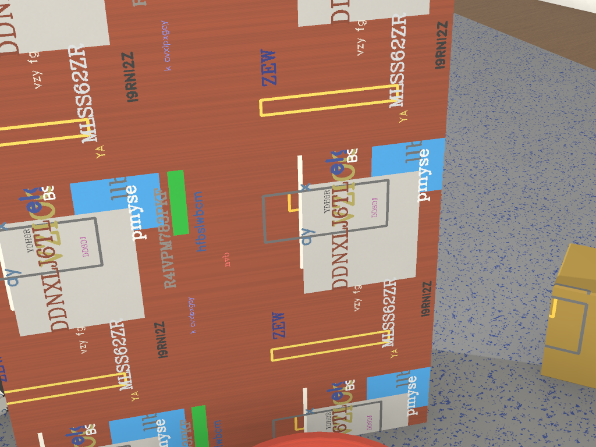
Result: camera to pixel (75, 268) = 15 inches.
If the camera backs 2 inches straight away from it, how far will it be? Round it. That would be 17 inches.
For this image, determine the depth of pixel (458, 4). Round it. That's 181 inches.
